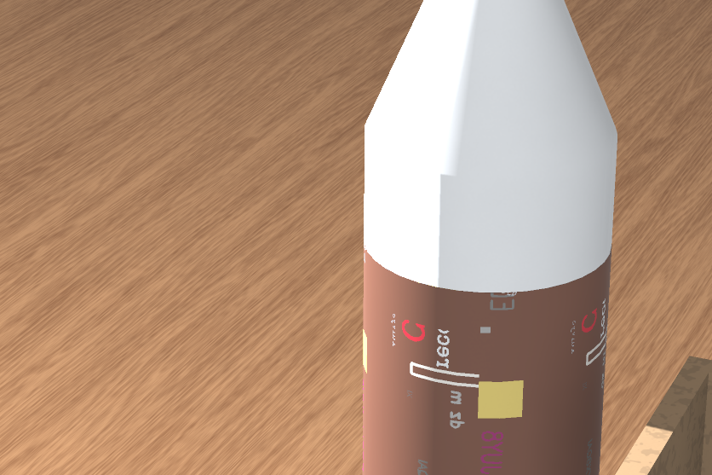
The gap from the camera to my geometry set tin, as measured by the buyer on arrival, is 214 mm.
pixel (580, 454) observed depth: 672 mm
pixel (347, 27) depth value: 3915 mm
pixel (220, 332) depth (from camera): 2798 mm
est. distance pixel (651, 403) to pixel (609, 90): 1091 mm
